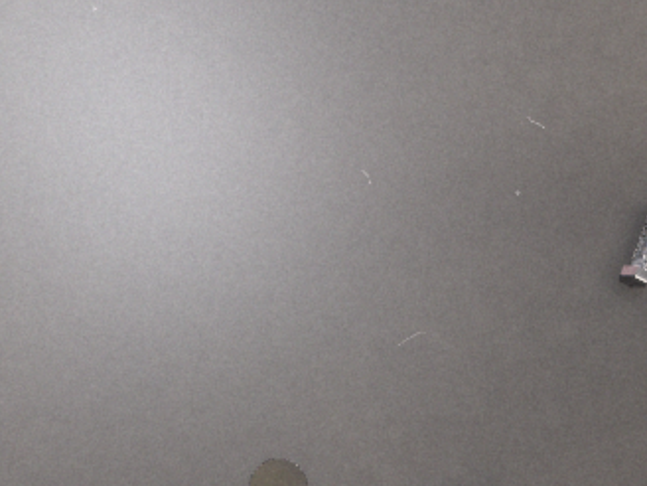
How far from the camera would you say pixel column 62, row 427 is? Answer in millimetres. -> roughly 167 millimetres
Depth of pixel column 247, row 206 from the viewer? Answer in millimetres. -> roughly 195 millimetres
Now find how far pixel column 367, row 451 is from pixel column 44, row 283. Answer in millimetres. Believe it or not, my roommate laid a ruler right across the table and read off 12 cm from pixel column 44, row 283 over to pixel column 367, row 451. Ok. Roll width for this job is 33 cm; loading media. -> 120 millimetres
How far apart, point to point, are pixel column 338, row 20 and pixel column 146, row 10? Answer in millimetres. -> roughly 72 millimetres
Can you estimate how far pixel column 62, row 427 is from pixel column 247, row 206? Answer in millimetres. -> roughly 94 millimetres
